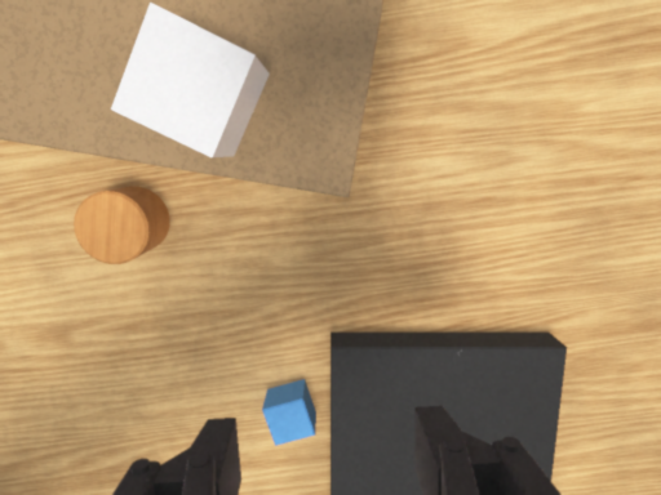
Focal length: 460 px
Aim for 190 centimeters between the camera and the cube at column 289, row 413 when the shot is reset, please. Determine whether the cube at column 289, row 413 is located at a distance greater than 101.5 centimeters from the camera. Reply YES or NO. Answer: NO
